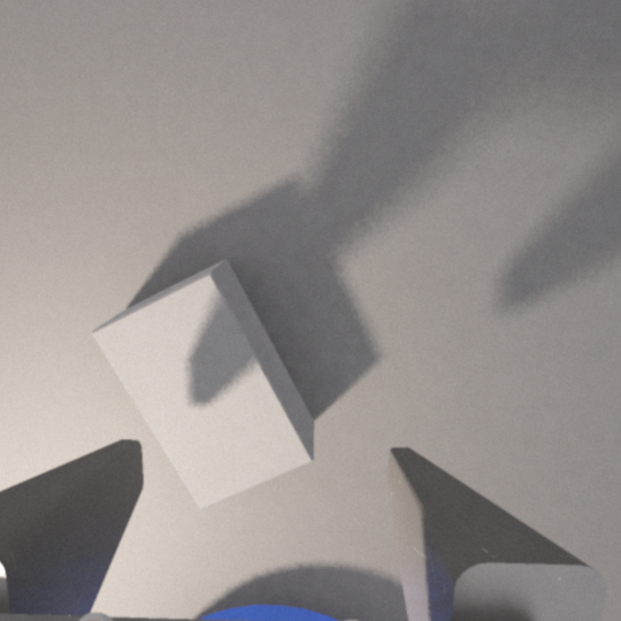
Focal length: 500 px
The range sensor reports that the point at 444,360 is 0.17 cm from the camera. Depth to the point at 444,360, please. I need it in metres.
Roughly 0.166 meters. The 0.17 cm figure must have the wrong number or unit.
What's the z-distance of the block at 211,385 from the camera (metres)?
roughly 0.142 meters
